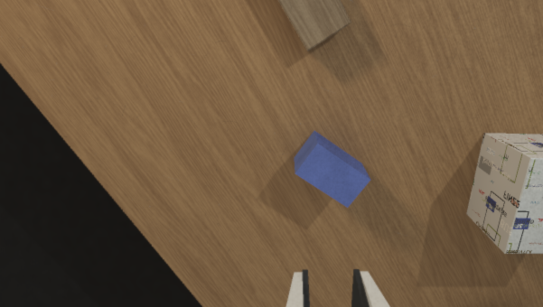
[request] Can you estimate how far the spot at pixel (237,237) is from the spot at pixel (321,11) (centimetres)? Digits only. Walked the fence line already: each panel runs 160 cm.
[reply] 22.9
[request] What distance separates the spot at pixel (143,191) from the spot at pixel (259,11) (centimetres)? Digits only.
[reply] 20
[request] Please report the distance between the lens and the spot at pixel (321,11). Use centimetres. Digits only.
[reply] 29.9
